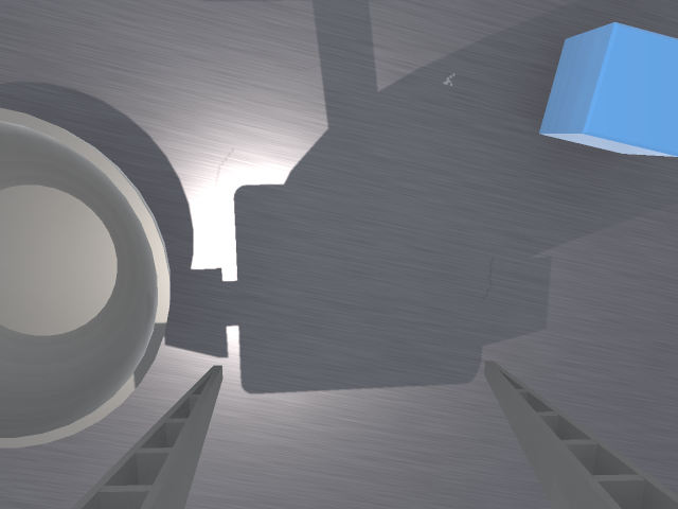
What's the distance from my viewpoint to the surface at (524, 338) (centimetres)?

19.6 centimetres

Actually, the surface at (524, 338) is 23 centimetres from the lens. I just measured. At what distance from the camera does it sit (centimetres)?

23 centimetres

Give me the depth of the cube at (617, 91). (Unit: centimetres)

17.8 centimetres

